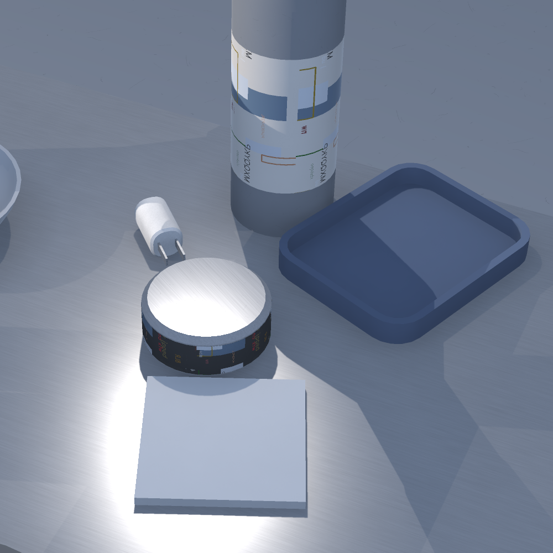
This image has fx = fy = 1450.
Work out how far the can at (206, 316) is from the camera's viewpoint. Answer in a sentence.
I'd say 0.928 meters.
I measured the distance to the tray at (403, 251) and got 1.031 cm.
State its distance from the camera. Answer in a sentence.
I think there's been a mix-up: it looks like 1.031 meters, not 1.031 cm.
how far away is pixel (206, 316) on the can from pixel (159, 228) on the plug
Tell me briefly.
roughly 0.107 meters
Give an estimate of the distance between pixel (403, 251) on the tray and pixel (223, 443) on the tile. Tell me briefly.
Approximately 0.225 meters.
